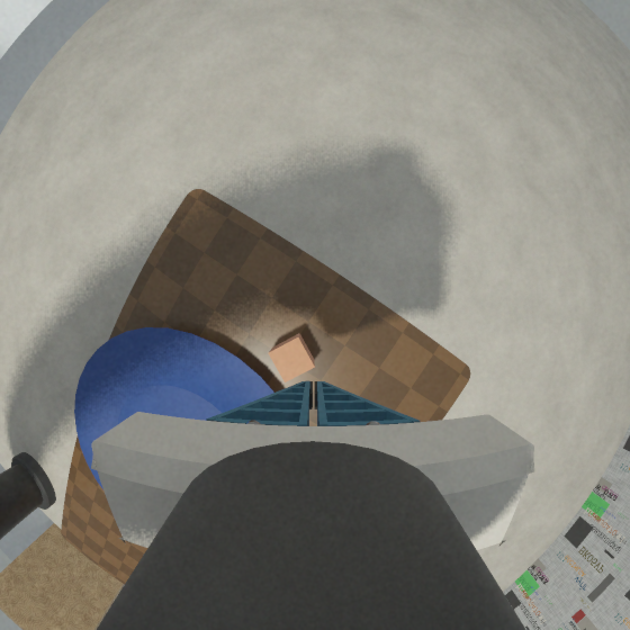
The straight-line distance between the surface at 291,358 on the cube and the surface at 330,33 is 0.34 m.
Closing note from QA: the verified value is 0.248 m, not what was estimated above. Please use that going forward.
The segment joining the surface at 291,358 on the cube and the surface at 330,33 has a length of 0.248 m.
